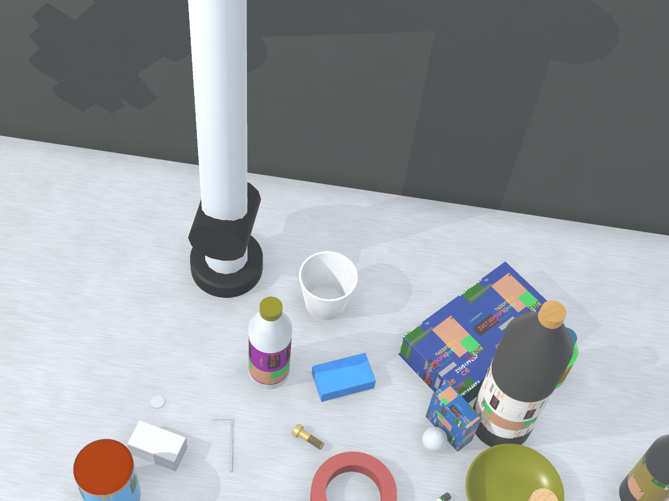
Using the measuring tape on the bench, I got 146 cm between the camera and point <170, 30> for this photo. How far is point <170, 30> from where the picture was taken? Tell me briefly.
The depth of point <170, 30> is 146 cm.
